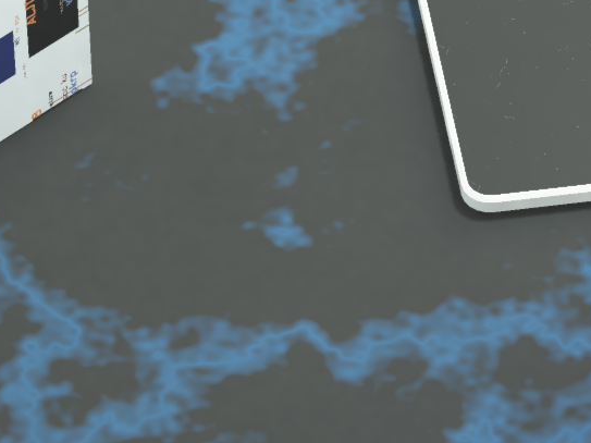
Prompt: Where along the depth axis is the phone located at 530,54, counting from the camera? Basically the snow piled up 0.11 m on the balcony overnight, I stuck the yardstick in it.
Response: The camera is 2.06 m from the phone located at 530,54.

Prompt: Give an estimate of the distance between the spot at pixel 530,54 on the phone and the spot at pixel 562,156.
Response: Approximately 0.05 m.

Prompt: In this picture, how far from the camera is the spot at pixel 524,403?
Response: About 1.96 m.

